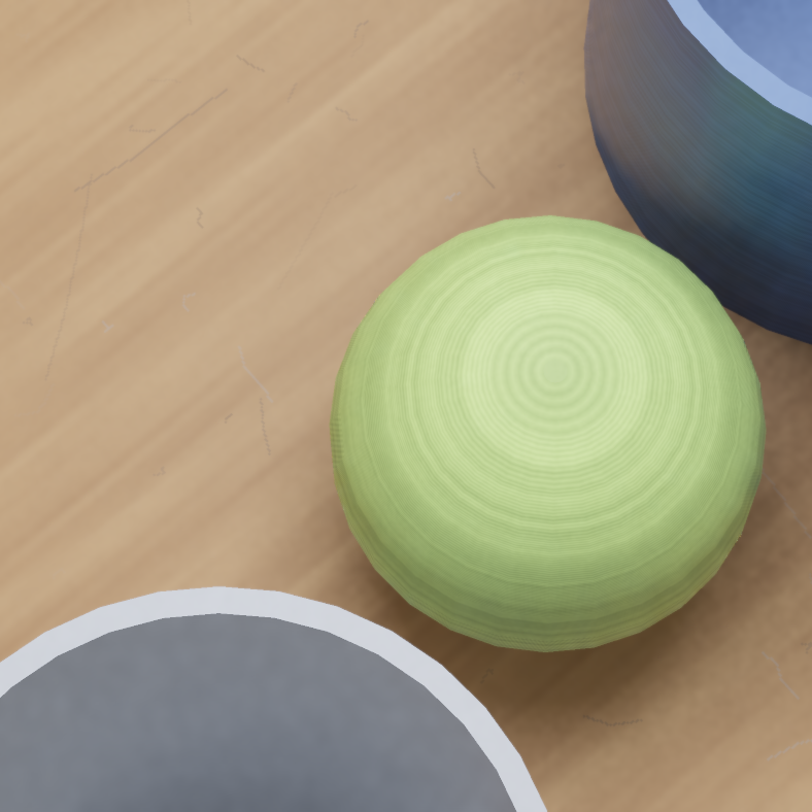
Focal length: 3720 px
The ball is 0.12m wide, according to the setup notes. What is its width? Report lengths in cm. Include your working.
Actual size ≈ 12.0 cm (given)
There's nothing to calculate: the width is 12.0 cm.
